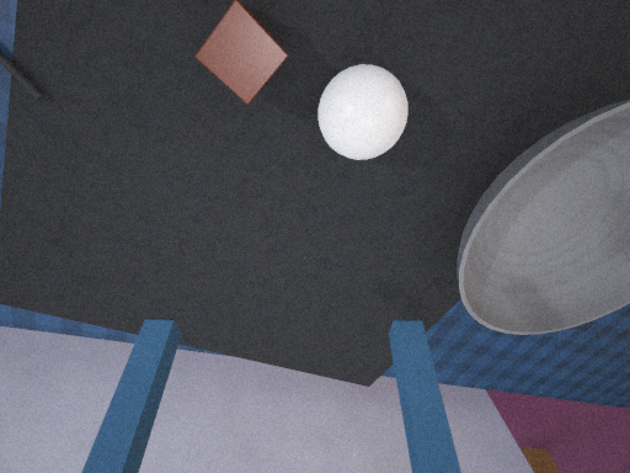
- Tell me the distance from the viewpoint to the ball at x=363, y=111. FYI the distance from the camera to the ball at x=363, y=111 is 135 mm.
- 135 mm
